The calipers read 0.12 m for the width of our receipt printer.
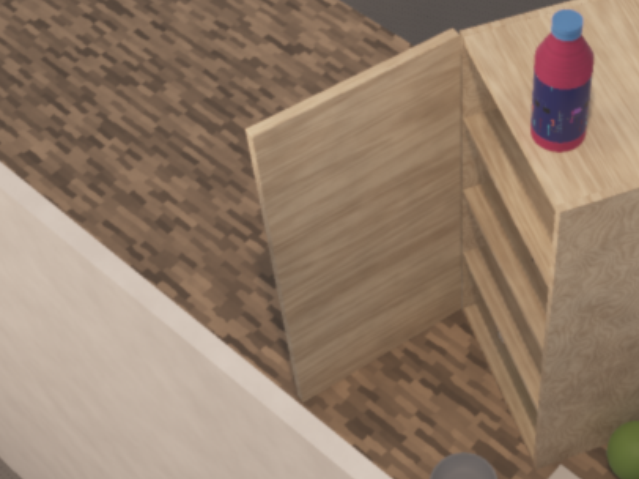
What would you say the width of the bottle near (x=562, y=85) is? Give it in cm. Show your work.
Distance from the camera: about 123.5 cm
Edges: (534, 78), (590, 84)
Size in the image = sqrt((590 - 534)^2 + (84 - 78)^2) = 56 px
Focal length: about 1270 px
Real size = distance from the camera * size in the image / focal length = 123.5 * 56 / 1270 = 5.4 cm
